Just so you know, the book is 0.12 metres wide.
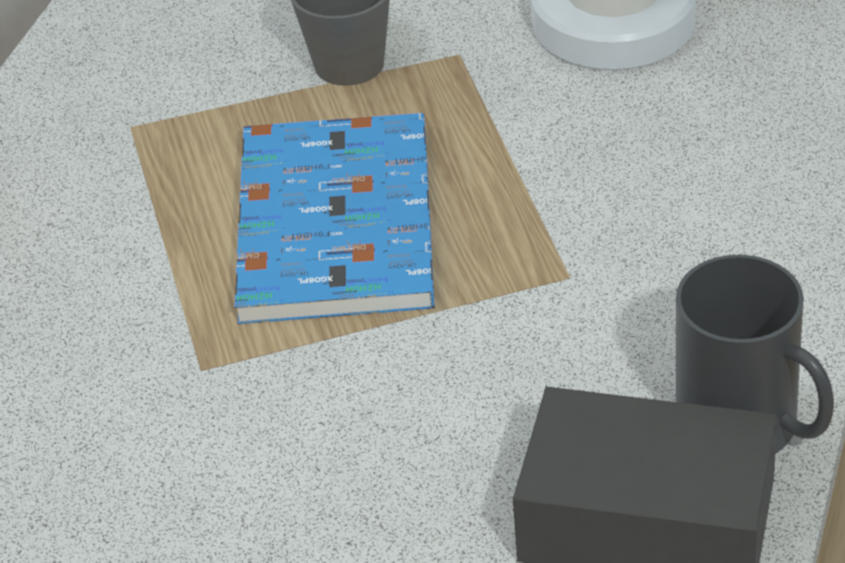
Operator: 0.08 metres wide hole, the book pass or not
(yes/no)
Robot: No.
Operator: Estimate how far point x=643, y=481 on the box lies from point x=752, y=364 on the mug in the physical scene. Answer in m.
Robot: 0.09
